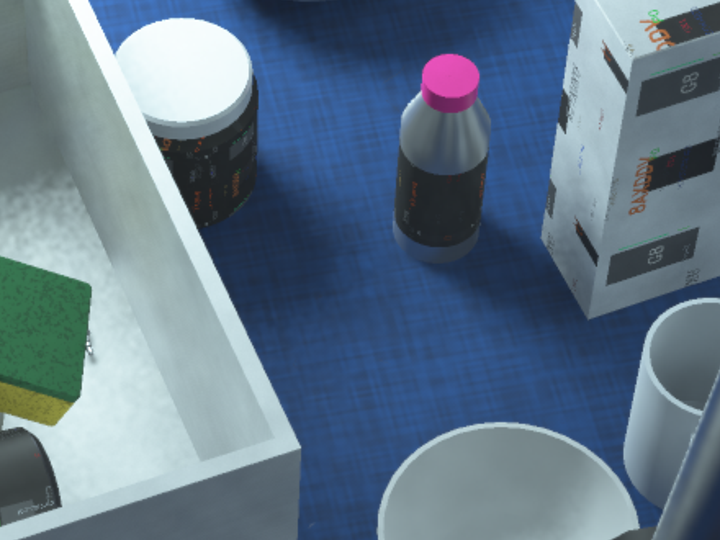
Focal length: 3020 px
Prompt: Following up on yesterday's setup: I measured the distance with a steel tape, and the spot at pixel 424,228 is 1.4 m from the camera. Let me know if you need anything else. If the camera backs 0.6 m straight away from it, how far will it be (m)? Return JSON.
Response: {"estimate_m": 2}

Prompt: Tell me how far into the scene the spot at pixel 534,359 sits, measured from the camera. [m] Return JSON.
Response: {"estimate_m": 1.39}

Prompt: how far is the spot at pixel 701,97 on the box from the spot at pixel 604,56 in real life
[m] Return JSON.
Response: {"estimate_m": 0.05}

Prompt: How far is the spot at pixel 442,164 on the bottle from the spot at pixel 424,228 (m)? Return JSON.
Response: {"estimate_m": 0.05}

